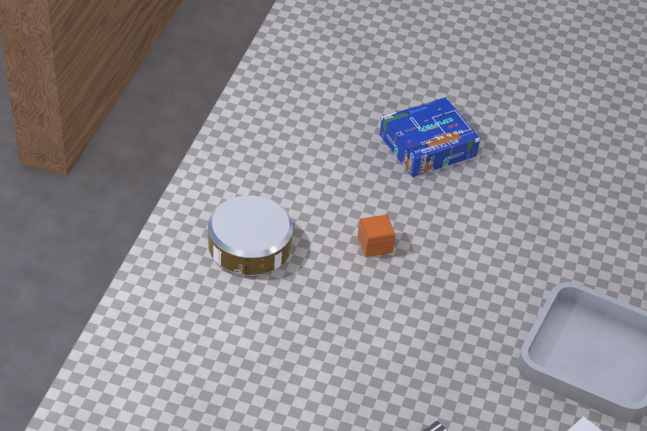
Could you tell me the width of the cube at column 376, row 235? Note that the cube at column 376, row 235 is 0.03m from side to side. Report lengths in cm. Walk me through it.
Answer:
Actual size = 3.0 cm (as stated)
Answer: 3.0 cm
